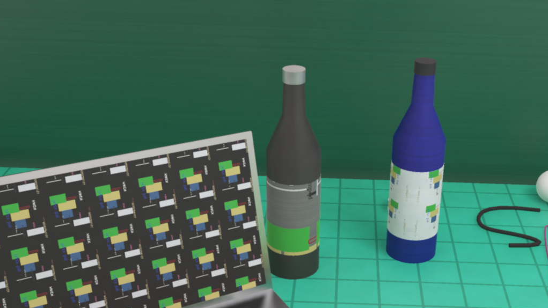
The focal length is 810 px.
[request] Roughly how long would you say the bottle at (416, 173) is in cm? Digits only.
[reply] 30.7
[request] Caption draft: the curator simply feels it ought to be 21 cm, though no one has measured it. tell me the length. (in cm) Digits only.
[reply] 30.7
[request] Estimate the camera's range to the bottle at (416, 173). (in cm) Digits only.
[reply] 114.6
